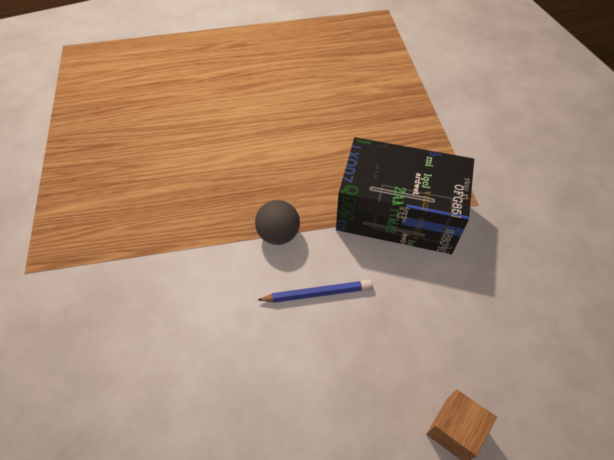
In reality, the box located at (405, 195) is 0.11m wide.
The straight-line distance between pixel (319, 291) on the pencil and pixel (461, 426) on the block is 0.16m.
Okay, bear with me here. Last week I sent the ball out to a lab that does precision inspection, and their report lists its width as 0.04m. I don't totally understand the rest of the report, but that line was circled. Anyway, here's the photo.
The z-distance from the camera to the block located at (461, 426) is 0.33m.
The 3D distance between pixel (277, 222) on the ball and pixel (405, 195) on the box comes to 0.11m.
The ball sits 0.42m from the camera.
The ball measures 0.04m across.
